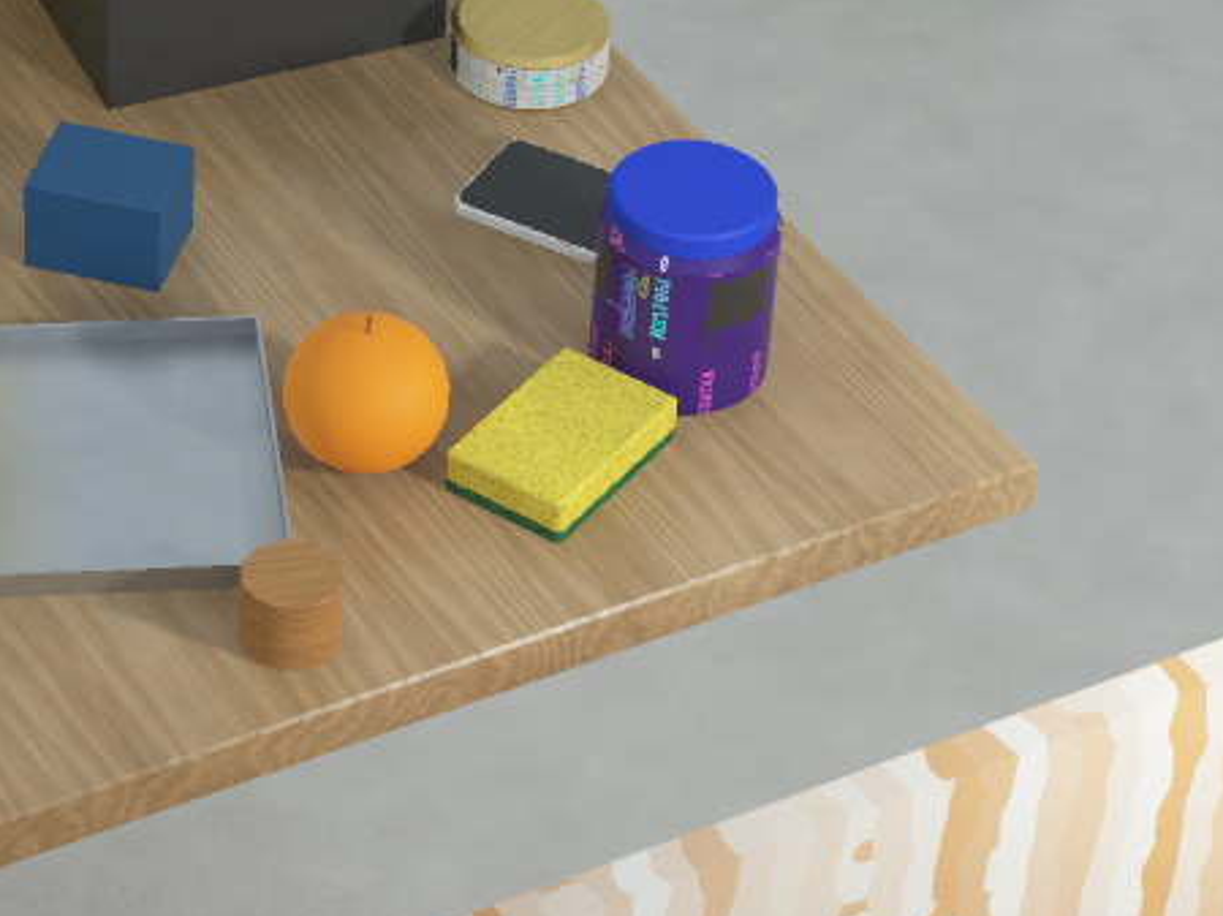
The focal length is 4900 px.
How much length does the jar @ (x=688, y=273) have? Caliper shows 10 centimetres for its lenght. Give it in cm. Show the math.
Physical size = 10.0 cm (given)
So the length is 10.0 cm.
